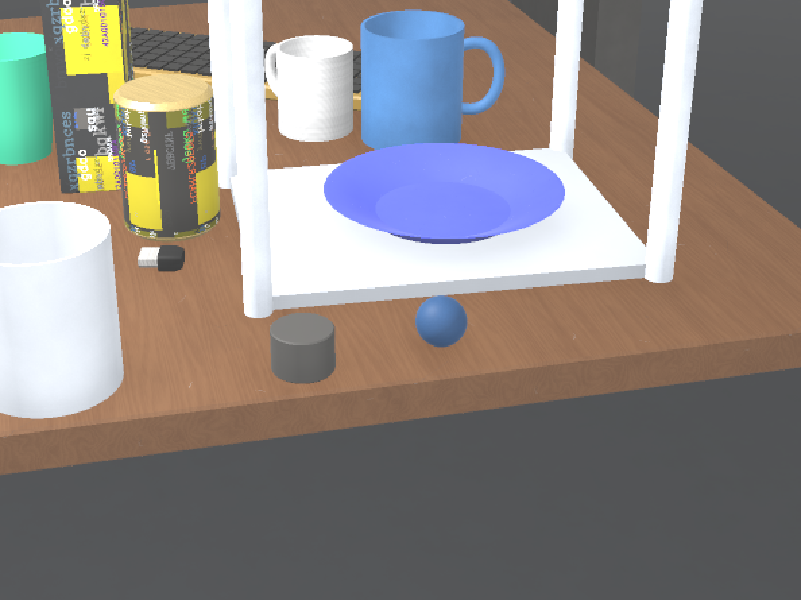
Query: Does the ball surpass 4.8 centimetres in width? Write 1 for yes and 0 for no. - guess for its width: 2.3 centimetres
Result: 0
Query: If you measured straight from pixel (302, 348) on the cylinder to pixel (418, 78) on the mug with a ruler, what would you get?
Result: 38.2 centimetres
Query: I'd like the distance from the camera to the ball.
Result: 84.5 centimetres
